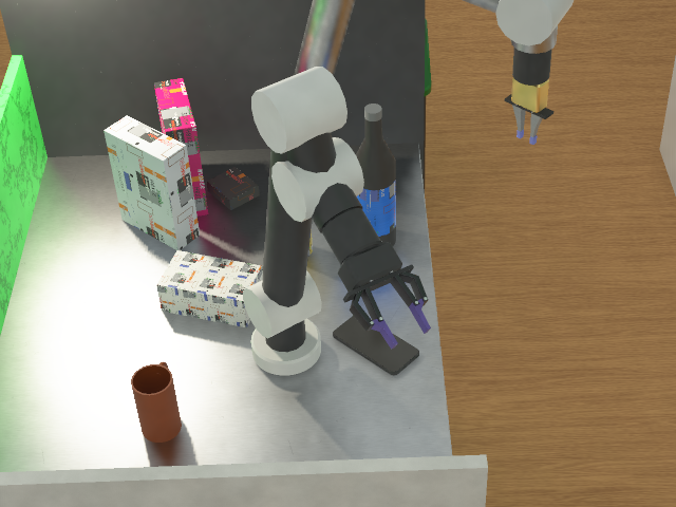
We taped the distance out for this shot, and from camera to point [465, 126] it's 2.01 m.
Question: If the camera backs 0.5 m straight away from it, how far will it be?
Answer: 2.51 m

